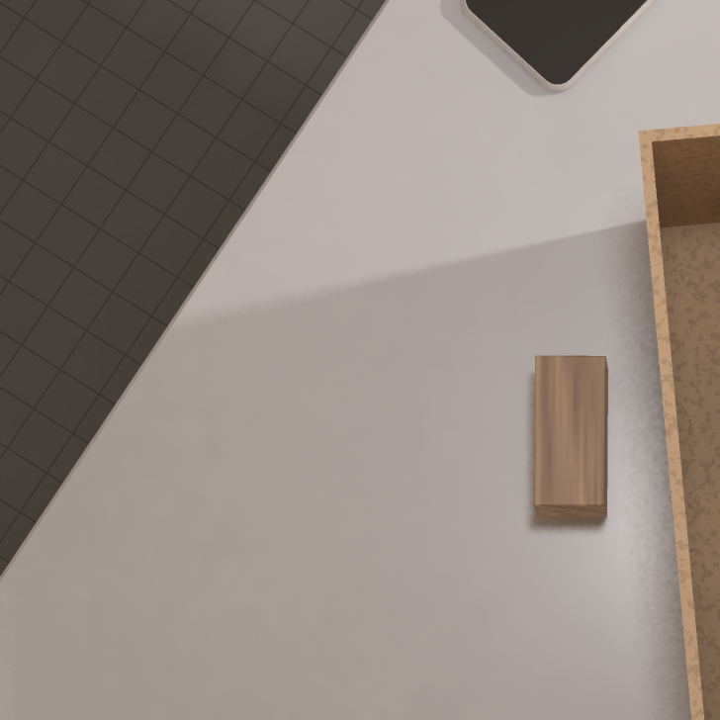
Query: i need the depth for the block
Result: About 1.68 metres
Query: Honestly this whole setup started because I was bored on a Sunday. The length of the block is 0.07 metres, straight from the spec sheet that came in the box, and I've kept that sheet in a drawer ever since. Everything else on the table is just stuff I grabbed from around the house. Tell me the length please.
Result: 0.07 metres
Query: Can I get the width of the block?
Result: About 0.03 metres
